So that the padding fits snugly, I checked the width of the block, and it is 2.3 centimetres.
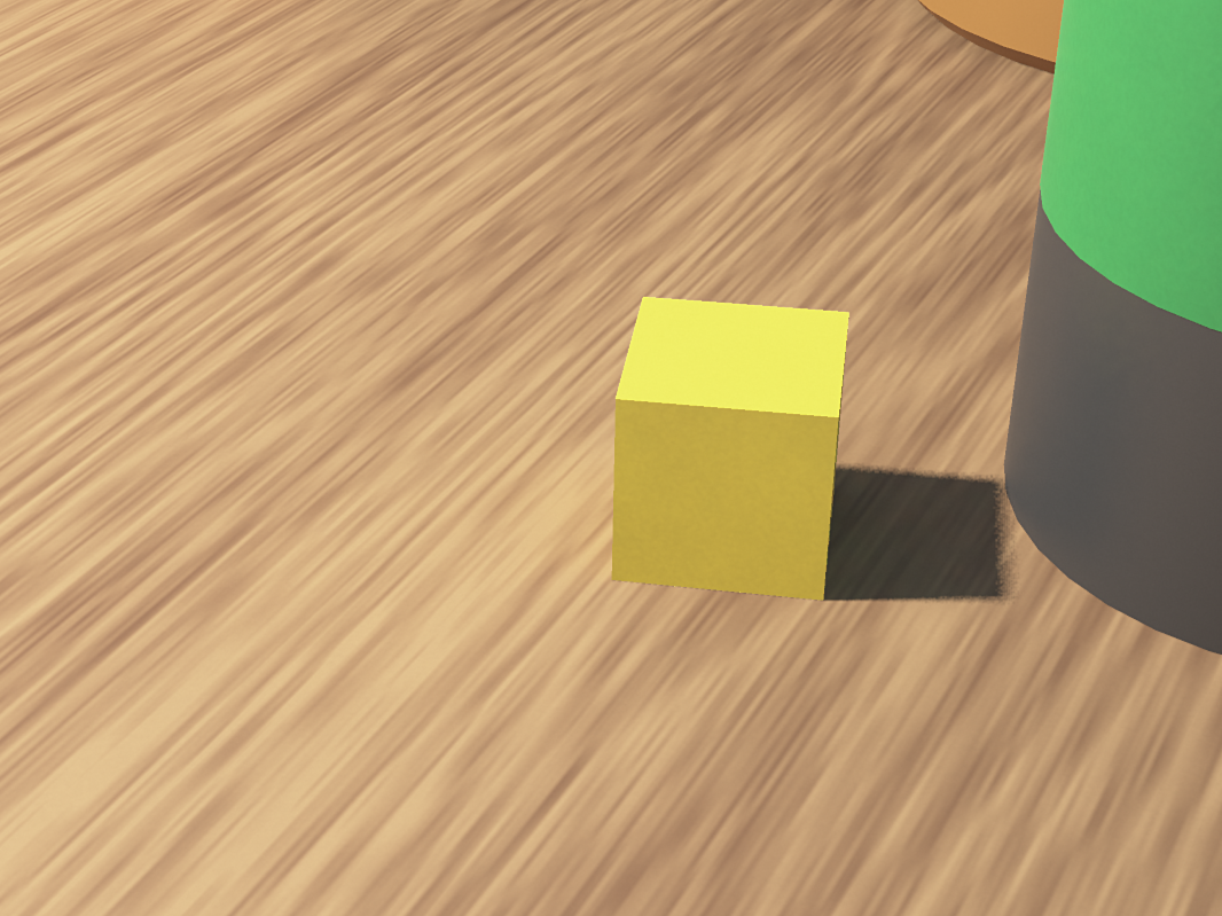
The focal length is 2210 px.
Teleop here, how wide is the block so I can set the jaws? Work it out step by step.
Actual span = 2.3 cm (from the question)
Answer: 2.3 cm
